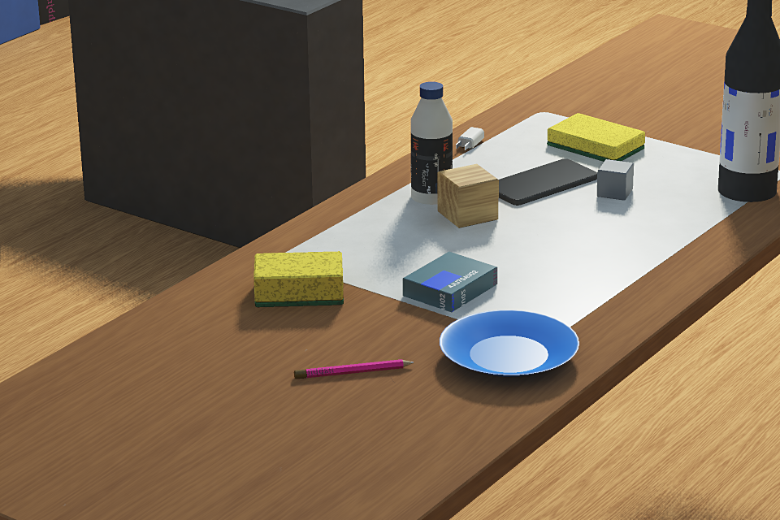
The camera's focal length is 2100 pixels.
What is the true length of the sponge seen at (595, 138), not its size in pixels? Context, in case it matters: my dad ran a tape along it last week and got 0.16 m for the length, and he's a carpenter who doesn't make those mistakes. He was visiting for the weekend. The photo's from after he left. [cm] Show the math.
Actual size ≈ 16.0 cm (given)
So the length is 16.0 cm.
